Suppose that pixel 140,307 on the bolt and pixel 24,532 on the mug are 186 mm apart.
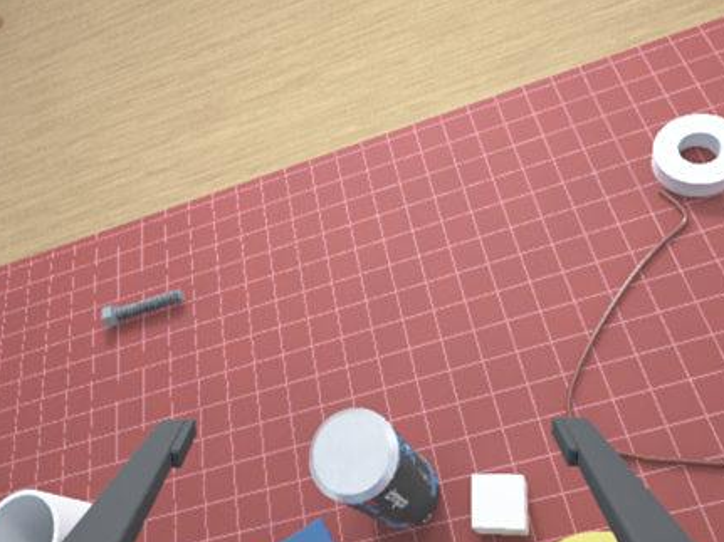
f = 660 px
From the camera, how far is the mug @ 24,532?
It's 468 mm away.
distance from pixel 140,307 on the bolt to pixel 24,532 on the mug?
That's given as 186 mm.
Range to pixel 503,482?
The depth is 395 mm.
